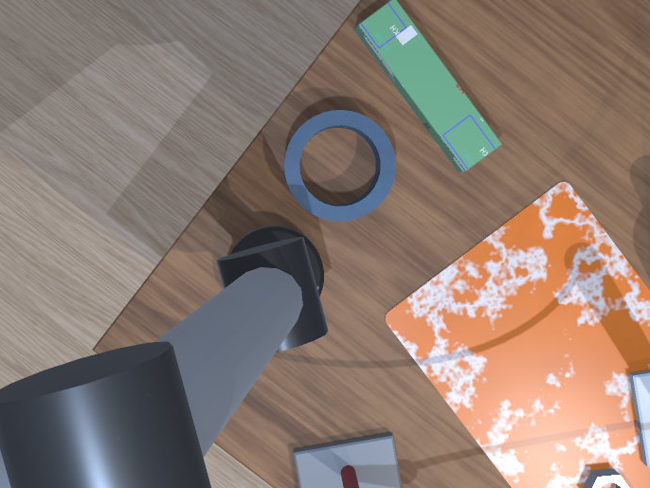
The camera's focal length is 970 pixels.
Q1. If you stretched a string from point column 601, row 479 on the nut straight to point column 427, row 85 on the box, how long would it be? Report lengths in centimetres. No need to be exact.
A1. Approx. 42 cm

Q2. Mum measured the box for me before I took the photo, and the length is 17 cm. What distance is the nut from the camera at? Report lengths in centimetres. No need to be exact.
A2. Approx. 95 cm

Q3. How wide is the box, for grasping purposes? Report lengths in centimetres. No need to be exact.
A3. Approx. 5 cm

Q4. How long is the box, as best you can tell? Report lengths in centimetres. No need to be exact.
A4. 17 cm

